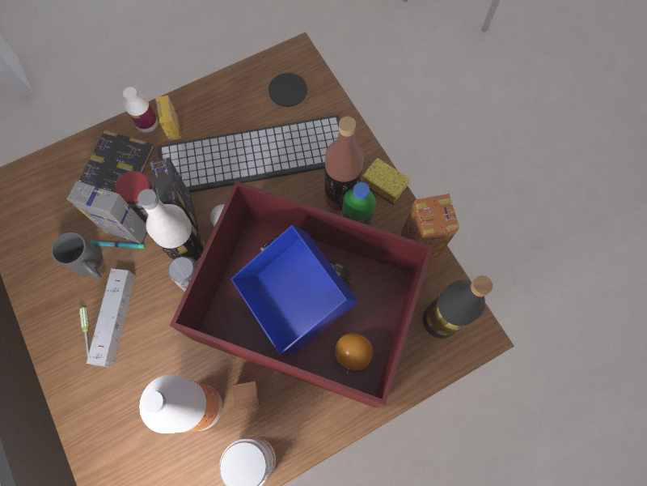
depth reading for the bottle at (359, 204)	99.6 cm
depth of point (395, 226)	115.6 cm
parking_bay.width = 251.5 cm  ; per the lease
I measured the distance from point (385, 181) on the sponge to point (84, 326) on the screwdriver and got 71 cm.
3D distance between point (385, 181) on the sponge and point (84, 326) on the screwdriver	71 cm
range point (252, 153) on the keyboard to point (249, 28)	131.2 cm
